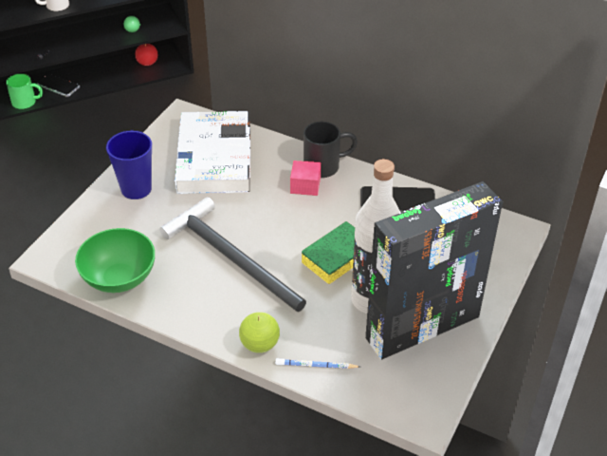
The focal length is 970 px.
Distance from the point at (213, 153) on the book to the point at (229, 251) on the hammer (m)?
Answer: 0.25m
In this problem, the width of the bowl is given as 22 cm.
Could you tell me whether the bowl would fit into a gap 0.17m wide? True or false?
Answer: False
